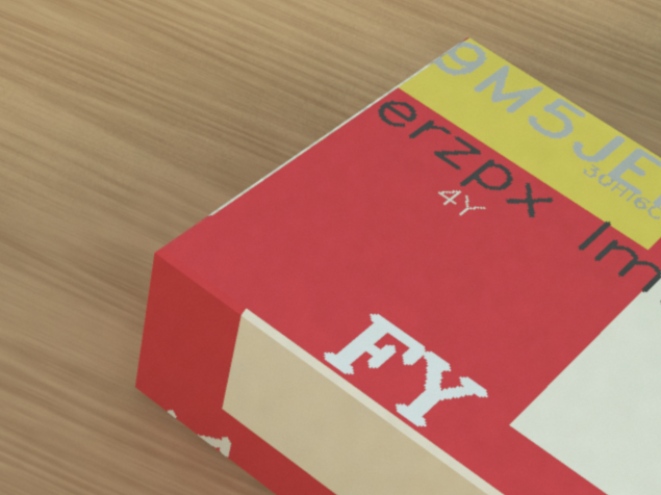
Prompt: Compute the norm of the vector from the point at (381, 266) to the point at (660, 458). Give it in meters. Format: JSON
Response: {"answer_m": 0.046}

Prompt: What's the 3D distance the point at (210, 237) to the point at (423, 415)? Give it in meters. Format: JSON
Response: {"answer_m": 0.039}

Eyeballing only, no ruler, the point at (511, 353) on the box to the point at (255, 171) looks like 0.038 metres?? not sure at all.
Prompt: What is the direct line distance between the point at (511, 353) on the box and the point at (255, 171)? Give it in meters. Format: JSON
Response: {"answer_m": 0.076}

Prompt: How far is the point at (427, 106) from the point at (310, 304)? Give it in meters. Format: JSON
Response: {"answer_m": 0.048}

